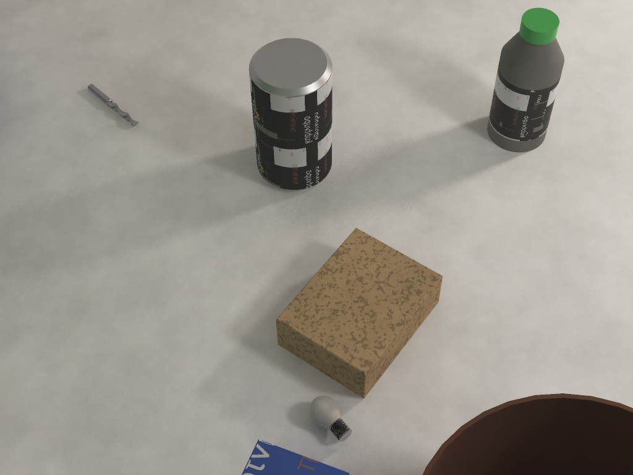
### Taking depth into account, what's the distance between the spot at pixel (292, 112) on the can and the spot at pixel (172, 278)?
About 6.5 in

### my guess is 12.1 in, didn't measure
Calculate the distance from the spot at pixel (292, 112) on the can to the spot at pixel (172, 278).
About 6.5 in

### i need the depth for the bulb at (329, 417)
About 28.2 in

